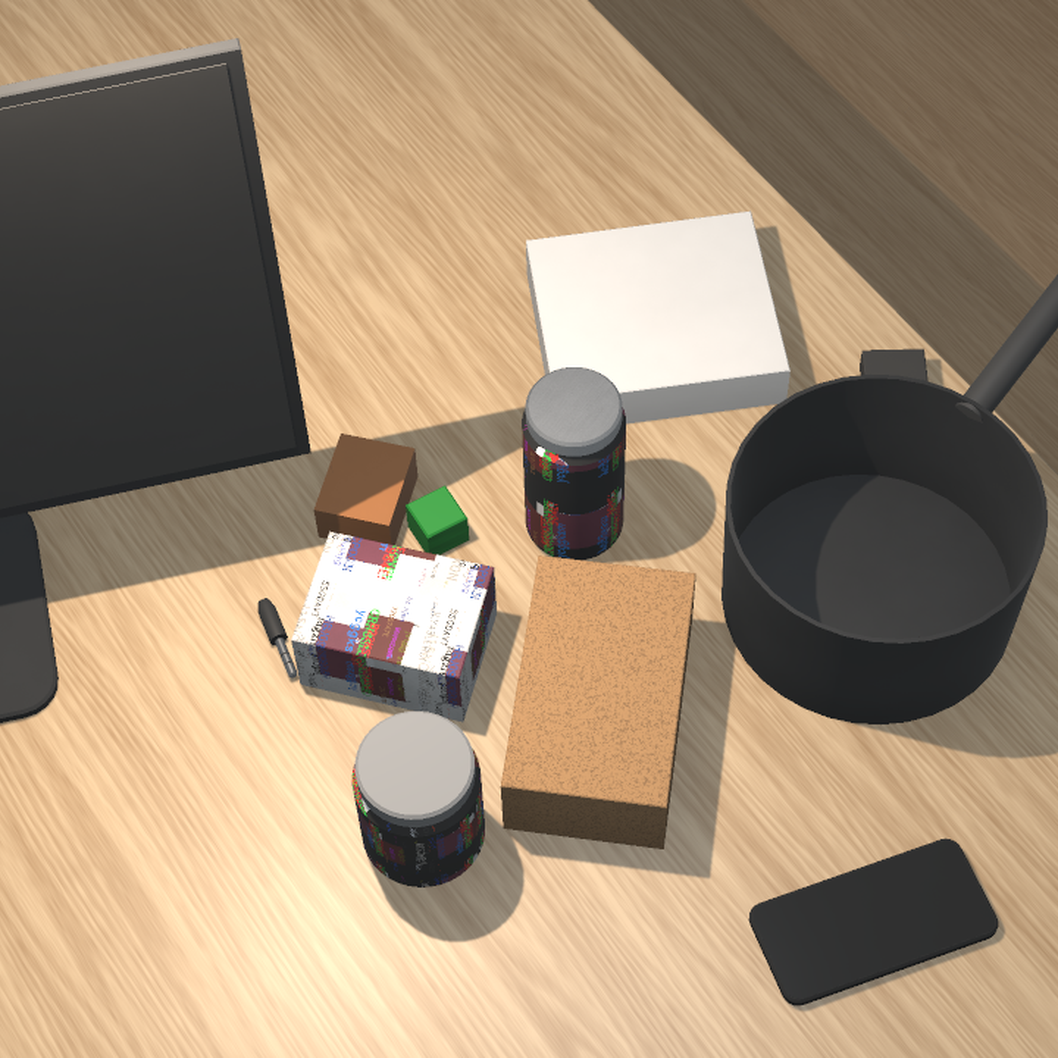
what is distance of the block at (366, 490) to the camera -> about 1.64 m
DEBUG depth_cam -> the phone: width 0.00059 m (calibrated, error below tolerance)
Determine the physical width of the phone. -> Roughly 0.07 m. The 0.00059 m figure must have the wrong number or unit.
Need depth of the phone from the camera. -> about 1.48 m
